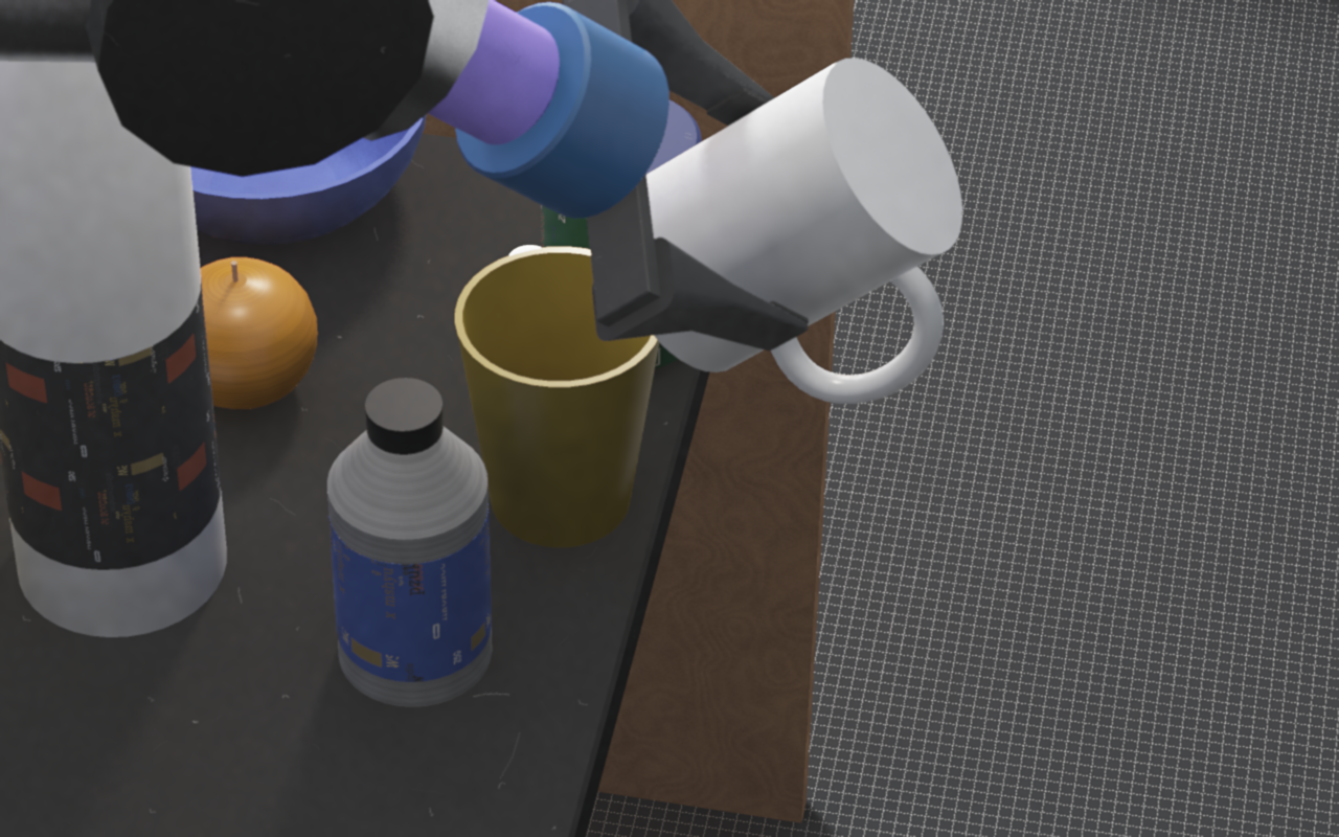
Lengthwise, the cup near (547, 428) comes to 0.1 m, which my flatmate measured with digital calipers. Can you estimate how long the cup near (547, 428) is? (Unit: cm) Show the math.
Actual size ≈ 10.0 cm (as stated)
There's nothing to calculate: the length is 10.0 cm.
